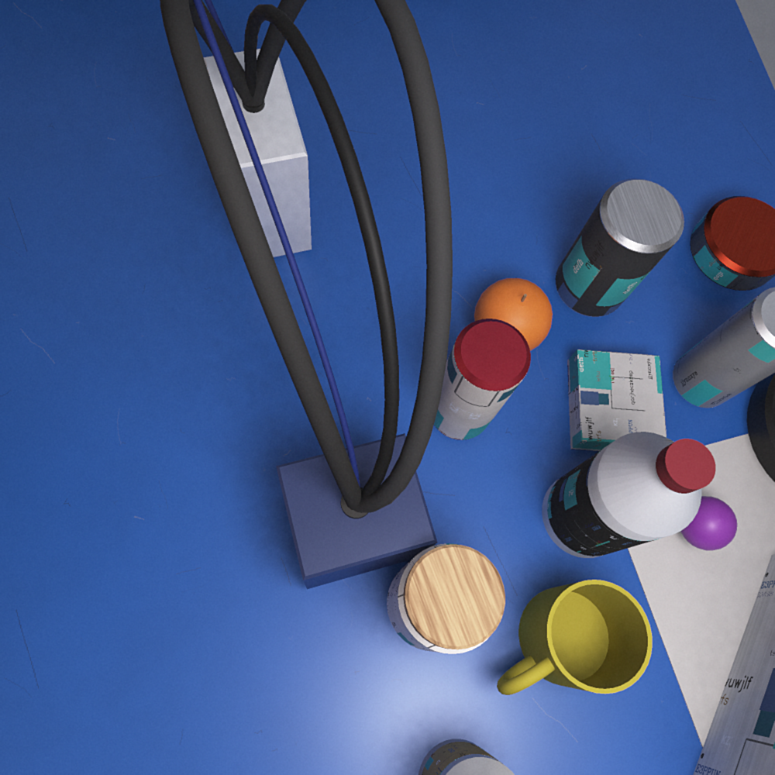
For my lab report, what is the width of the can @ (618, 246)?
2.5in
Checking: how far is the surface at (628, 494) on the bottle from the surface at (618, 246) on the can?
7.9in
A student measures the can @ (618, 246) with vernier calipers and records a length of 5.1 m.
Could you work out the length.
It looks closer to 5.1in, so I'd double-check that 5.1 m.
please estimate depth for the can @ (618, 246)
21.2in
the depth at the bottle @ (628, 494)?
17.4in
